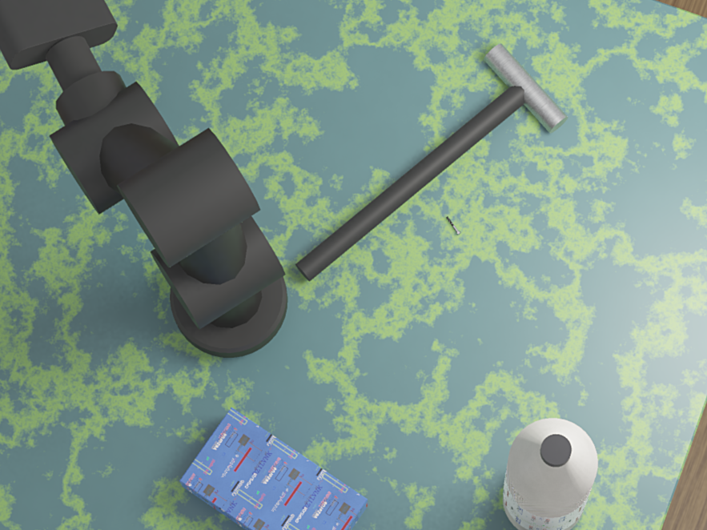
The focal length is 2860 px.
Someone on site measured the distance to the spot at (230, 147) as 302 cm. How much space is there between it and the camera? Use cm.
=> 302
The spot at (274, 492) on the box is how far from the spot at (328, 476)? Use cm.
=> 6
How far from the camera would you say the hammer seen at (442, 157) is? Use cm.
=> 299
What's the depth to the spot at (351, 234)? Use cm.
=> 297
